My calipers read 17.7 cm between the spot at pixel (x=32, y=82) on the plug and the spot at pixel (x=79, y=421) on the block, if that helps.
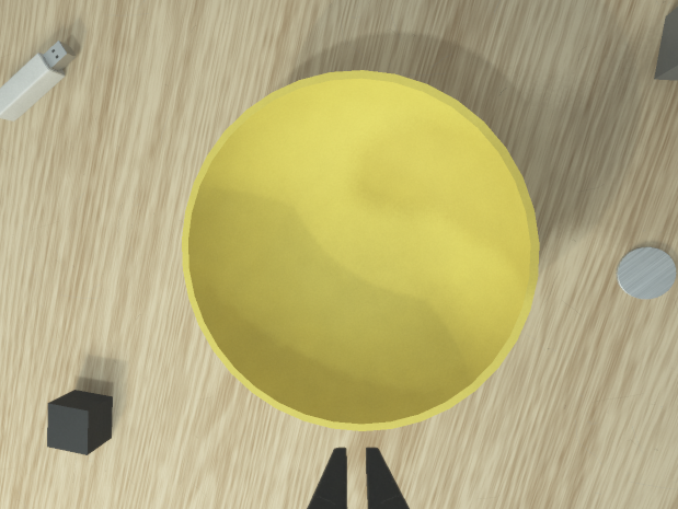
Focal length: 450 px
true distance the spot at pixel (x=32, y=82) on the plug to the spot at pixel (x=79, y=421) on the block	17.7 cm.
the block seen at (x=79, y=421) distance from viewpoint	23.6 cm.
